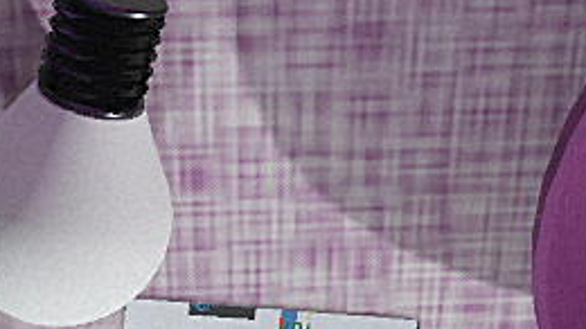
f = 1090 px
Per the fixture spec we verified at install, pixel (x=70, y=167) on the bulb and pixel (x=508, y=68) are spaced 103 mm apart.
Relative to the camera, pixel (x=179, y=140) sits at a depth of 249 mm.
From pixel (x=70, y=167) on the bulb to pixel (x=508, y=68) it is 103 mm.
